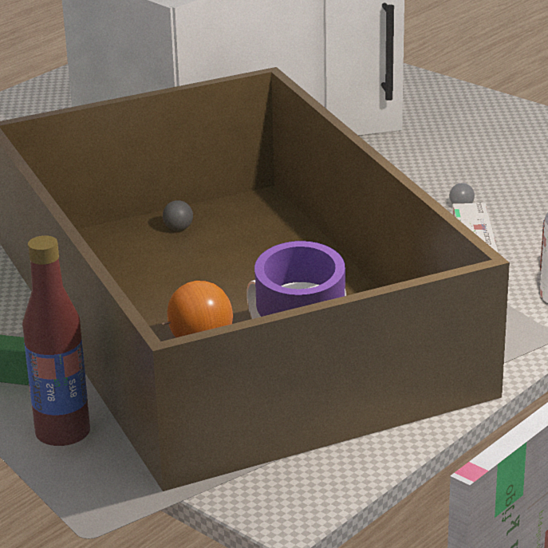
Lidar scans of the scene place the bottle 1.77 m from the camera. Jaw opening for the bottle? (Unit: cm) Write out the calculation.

Distance = 177.0 cm (as stated)
Edges: (25, 343), (80, 337)
Apparent span = sqrt((80 - 25)**2 + (343 - 337)**2) = 55 px
Focal length ~ 1700 px
Real span = distance * apparent span / focal length = 177.0 * 55 / 1700 = 5.7 cm
